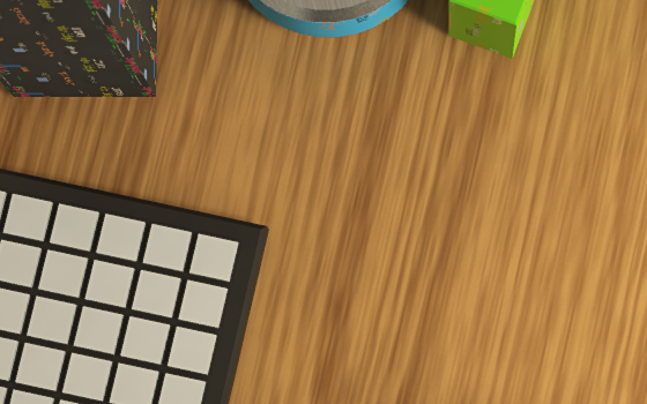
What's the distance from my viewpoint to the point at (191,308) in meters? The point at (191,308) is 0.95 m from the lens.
0.95

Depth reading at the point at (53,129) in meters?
0.982

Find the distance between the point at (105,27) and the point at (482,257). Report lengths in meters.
0.196

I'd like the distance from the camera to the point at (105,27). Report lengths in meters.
0.86

